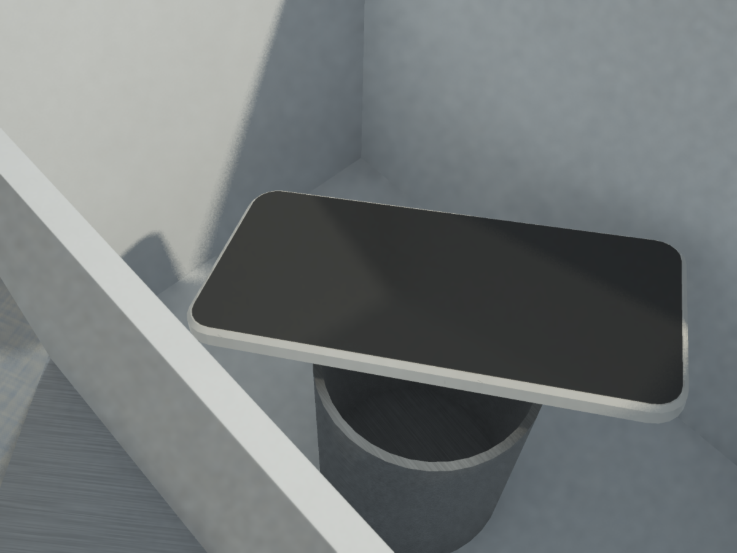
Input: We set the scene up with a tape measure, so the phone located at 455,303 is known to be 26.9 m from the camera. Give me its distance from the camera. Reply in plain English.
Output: That 26.9 m doesn't fit this picture. I'd estimate 26.9 cm.
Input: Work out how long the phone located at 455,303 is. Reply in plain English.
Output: Maybe 15.9 cm.
